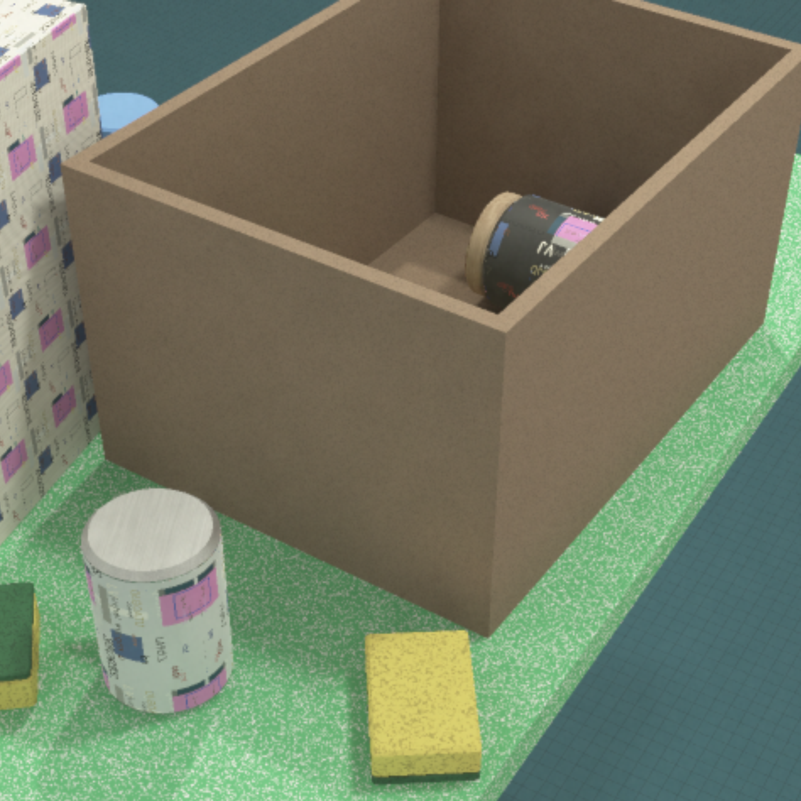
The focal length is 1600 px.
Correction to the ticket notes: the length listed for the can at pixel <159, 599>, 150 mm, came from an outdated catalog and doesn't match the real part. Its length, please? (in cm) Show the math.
Depth ≈ 87.8 cm
Opposite edges: (145, 489), (170, 712)
Apparent size = √((170 − 145)² + (712 − 489)²) = 224 px
Actual size = depth × apparent size ÷ focal length = 87.8 × 224 ÷ 1600 = 12.3 cm
